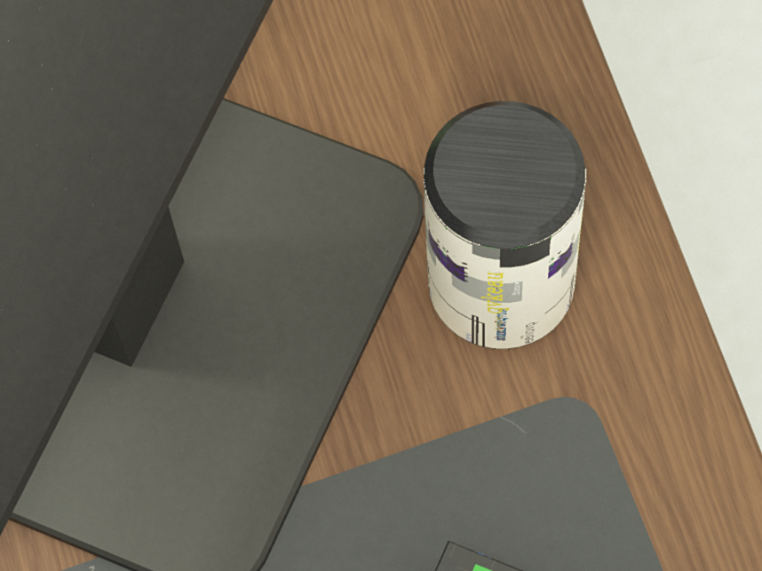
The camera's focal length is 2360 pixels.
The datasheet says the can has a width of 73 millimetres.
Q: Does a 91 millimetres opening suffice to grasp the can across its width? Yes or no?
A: Yes
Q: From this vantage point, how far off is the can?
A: Depth: 1082 millimetres.
